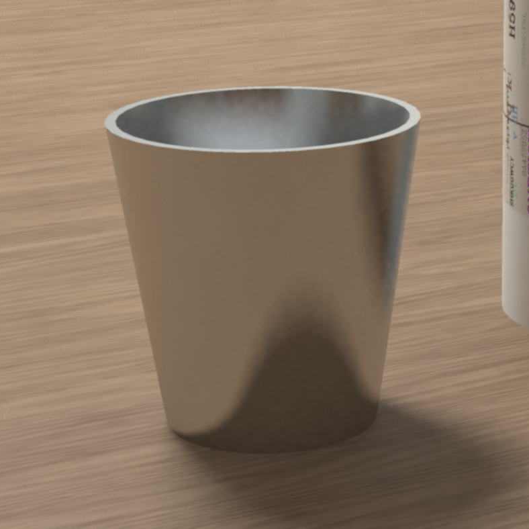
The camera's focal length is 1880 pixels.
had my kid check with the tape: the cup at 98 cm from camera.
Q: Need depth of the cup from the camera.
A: 98 cm
